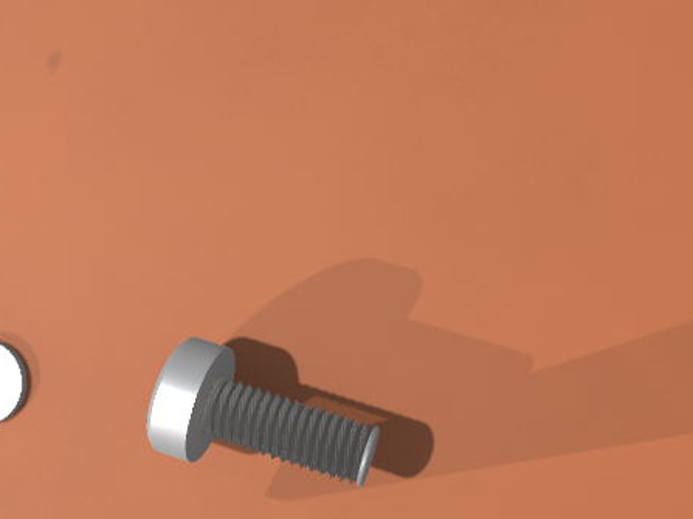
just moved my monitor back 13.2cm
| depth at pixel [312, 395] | 16.8cm. |
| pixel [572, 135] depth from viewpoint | 16.1cm. |
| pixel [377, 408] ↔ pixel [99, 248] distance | 6.7cm. |
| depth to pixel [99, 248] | 17.7cm. |
